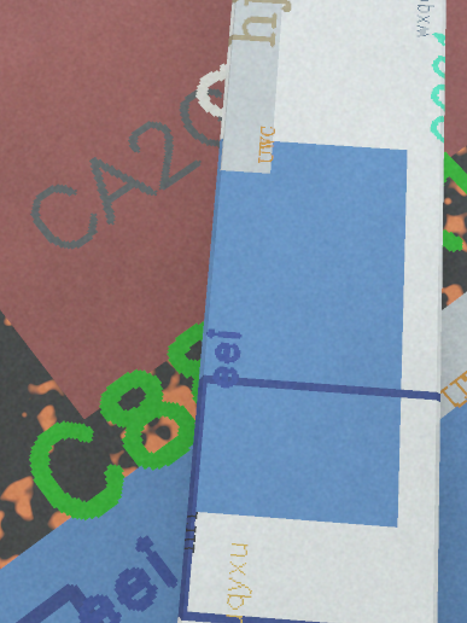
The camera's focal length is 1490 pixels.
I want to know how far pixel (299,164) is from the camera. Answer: About 27.5 cm.
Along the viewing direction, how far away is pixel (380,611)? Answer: About 24.3 cm.
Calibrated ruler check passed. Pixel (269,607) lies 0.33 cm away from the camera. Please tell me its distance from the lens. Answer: It looks closer to 24.3 cm, so I'd double-check that 0.33 cm.
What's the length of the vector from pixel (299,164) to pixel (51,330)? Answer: About 7 cm.
